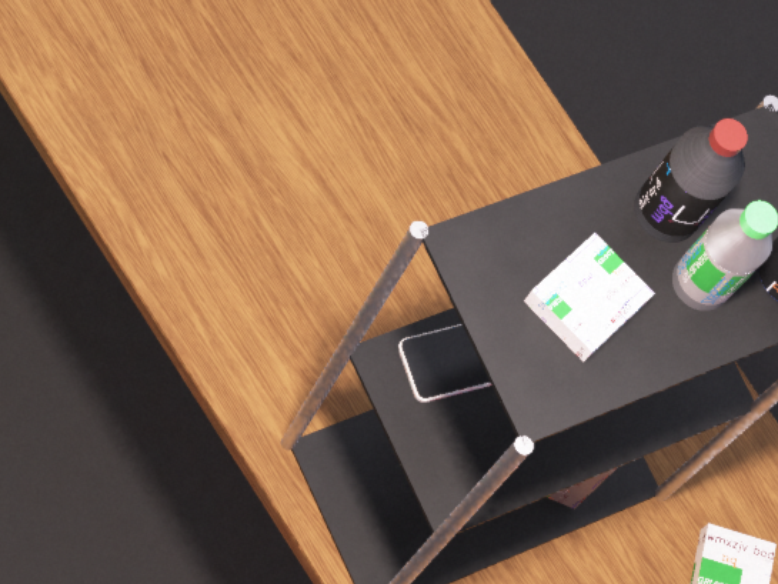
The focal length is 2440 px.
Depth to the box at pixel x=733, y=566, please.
2.77 metres
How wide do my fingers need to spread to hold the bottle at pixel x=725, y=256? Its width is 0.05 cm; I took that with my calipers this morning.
0.05 cm can't be right. It looks like about 0.05 metres.
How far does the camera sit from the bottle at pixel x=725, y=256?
2.11 metres
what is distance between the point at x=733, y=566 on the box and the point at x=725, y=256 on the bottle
0.75 metres
